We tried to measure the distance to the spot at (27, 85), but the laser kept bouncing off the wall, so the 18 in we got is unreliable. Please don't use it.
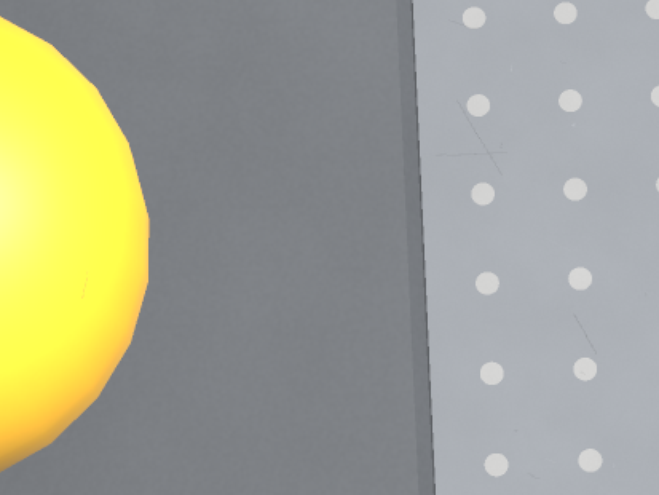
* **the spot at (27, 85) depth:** 22.3 in
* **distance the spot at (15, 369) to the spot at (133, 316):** 1 in
